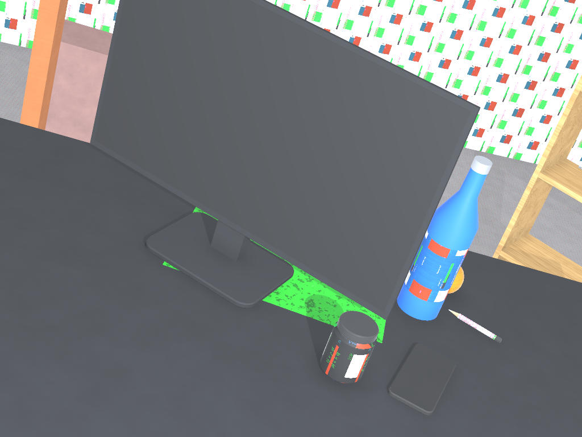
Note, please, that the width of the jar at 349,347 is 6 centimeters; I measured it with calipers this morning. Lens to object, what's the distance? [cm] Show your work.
Actual span = 6.0 cm (from the question)
Endpoints: (329, 338), (370, 355)
Span in the image = sqrt((370 - 329)^2 + (355 - 338)^2) = 44 px
Focal length: about 960 px
Depth = focal length * actual span / span in the image = 960 * 6.0 / 44 = 130.9 cm
